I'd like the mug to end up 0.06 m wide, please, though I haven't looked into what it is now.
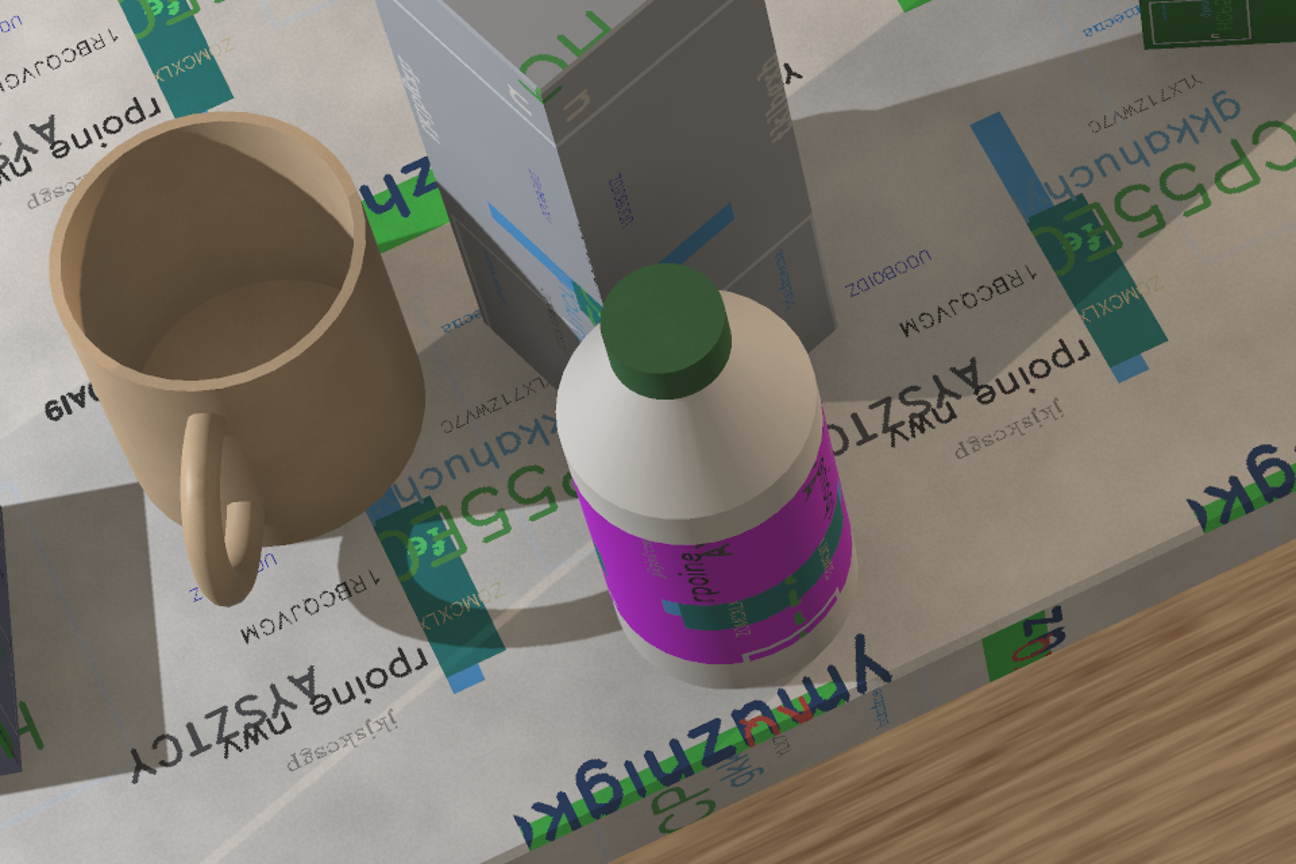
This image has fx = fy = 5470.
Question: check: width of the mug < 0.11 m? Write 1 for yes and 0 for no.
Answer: 1

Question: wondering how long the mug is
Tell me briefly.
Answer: About 0.12 m.

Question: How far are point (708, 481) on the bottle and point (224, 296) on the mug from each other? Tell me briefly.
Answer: approx 0.21 m

